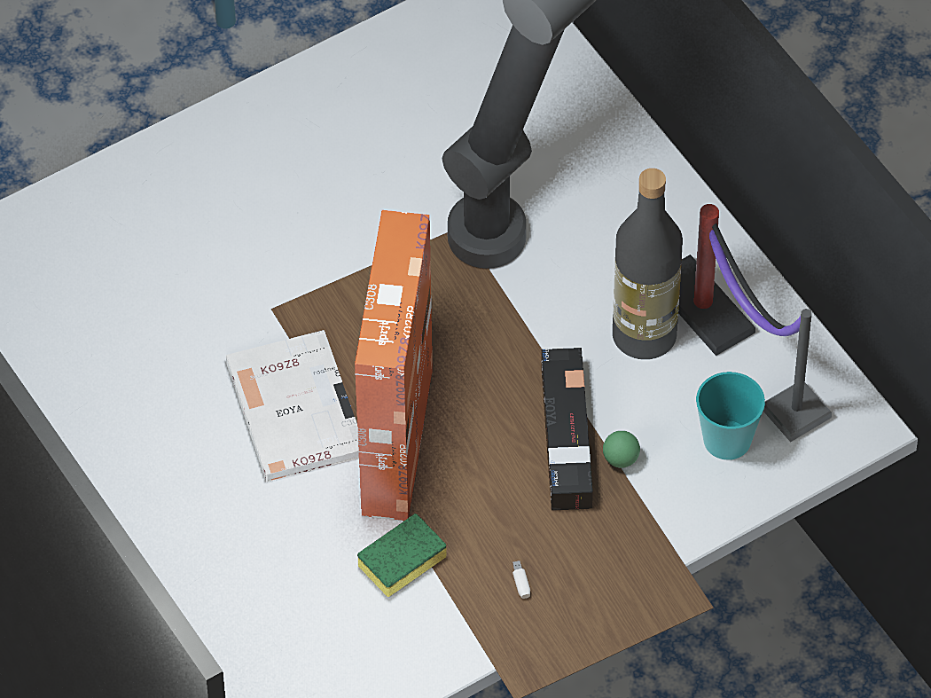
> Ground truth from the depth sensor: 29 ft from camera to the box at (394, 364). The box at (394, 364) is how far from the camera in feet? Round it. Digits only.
29
